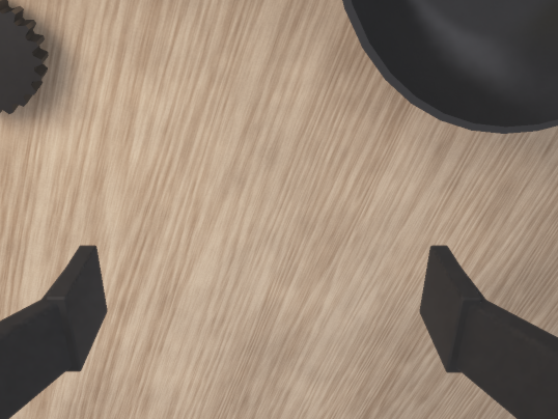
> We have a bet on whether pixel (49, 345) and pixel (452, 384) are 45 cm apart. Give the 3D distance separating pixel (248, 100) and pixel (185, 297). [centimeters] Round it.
11
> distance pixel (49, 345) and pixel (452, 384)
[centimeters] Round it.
31
